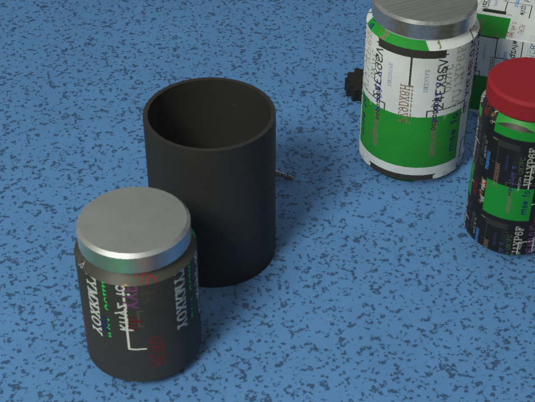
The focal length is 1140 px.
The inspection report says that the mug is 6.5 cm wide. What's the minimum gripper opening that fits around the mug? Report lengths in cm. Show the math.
Real size: about 6.5 cm (given)
Answer: 6.5 cm
